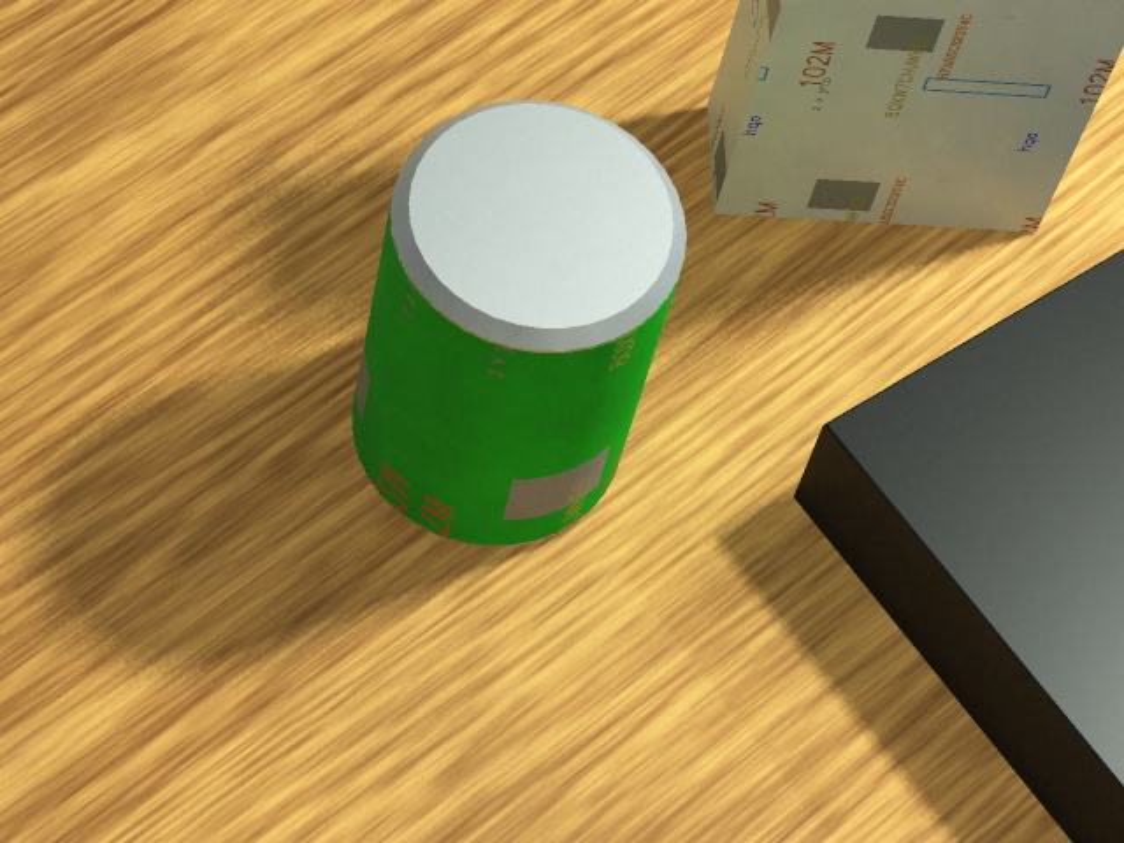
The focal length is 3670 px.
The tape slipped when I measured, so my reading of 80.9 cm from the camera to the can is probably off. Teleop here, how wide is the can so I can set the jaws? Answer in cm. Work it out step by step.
Depth: about 92.3 cm
Endpoints: (376, 280), (649, 366)
Size in the image = sqrt((649 - 376)^2 + (366 - 280)^2) = 286 px
Real size = depth * size in the image / focal length = 92.3 * 286 / 3670 = 7.2 cm
